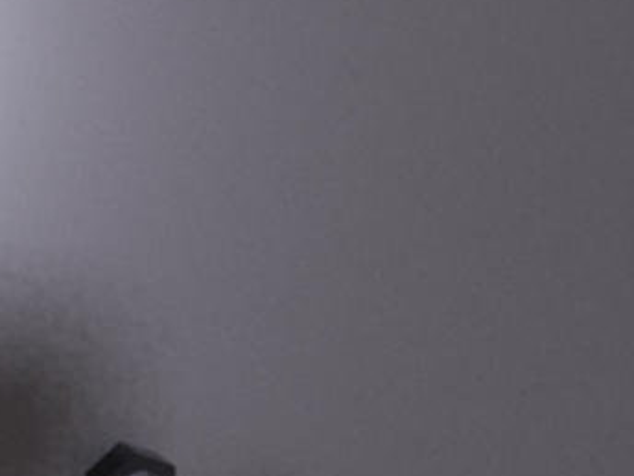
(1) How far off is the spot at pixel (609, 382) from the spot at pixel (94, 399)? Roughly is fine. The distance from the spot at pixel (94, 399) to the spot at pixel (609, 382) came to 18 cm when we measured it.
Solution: 18 cm
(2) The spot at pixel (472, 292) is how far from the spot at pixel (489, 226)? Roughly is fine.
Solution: 2 cm
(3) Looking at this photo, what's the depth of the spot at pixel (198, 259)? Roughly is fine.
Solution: 21 cm
